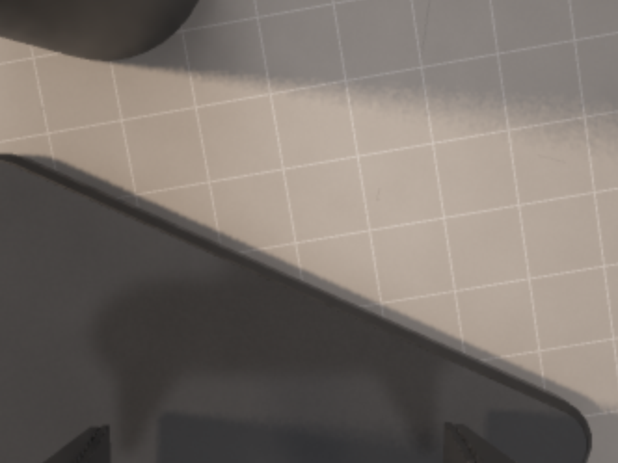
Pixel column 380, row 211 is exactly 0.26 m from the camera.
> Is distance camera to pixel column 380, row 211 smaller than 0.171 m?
No
